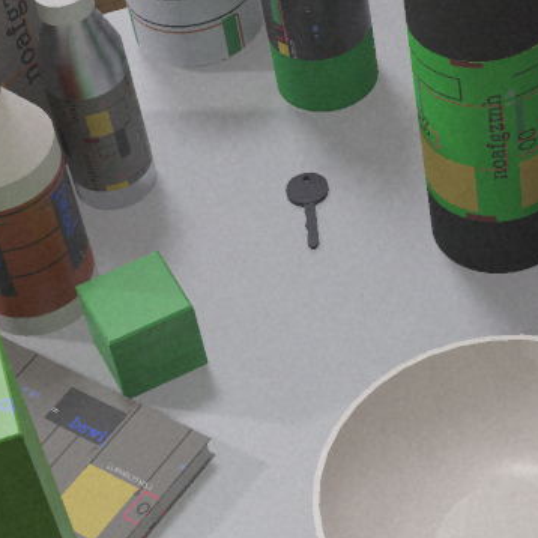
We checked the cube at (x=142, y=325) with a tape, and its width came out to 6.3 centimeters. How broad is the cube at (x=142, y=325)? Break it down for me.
True size = 6.3 cm (given)
There's nothing to calculate: the width is 6.3 cm.
